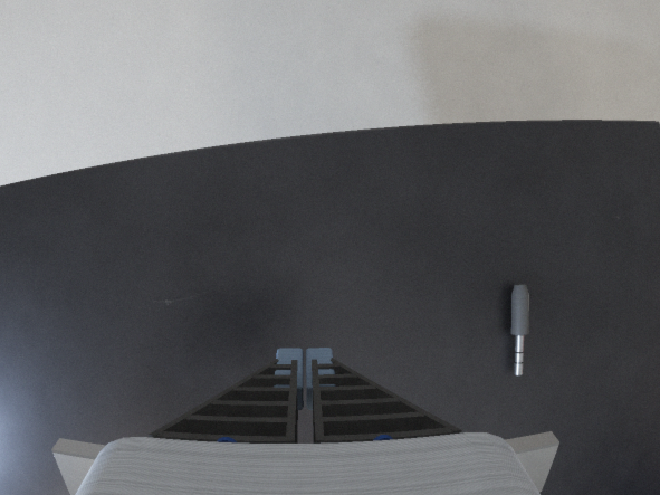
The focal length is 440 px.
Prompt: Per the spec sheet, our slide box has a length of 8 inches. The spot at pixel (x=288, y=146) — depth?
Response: around 10 inches

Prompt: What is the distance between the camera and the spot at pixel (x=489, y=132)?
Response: around 12 inches

